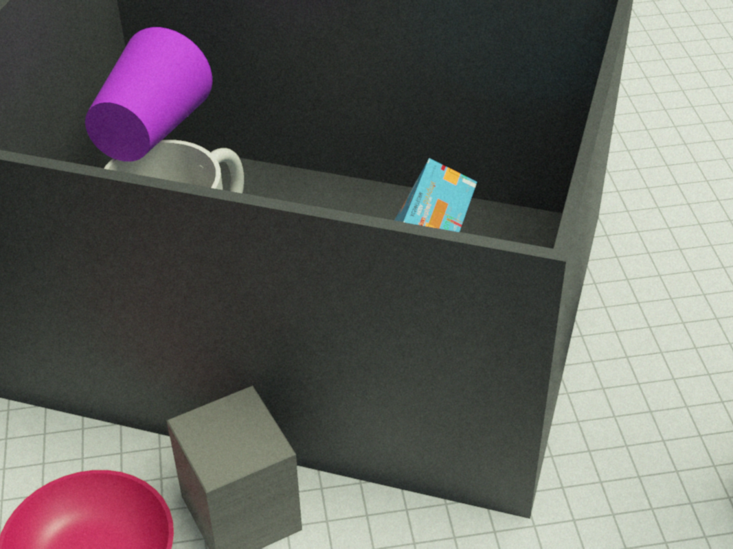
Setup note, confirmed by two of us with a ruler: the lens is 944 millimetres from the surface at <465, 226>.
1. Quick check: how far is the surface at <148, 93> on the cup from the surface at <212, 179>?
I get 80 millimetres.
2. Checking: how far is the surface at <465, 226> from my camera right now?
944 millimetres.
